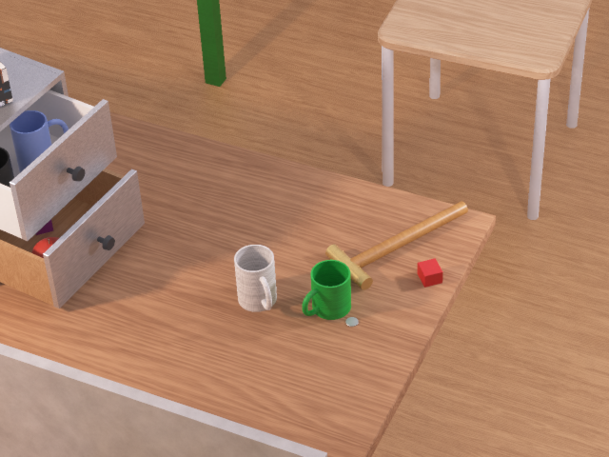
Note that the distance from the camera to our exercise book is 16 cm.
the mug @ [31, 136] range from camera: 273 cm
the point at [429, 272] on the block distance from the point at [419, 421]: 67 cm
